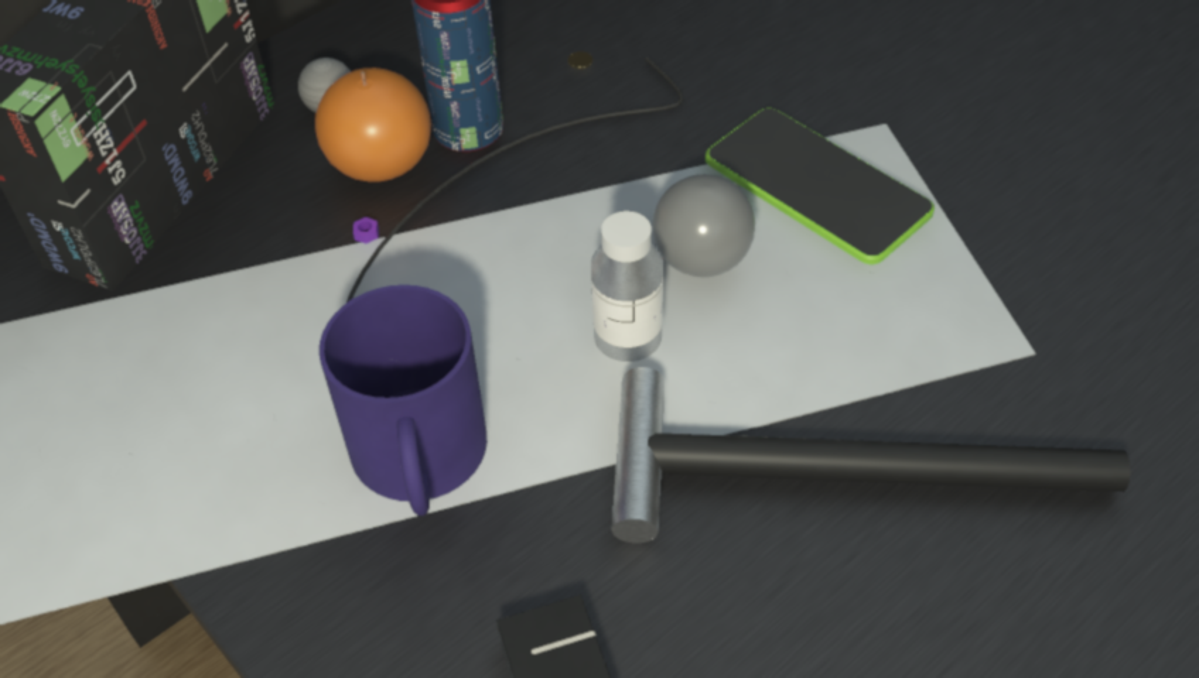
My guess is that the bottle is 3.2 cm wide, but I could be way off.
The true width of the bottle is 4.4 cm.
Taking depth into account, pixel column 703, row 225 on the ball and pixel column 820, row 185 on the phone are 13.5 cm apart.
